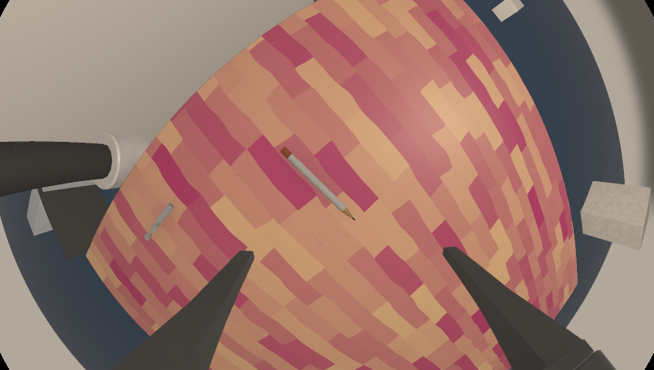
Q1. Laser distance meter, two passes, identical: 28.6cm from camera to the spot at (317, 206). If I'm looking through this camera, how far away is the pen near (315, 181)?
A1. 27.4cm.

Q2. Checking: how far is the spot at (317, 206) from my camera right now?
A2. 28.6cm.

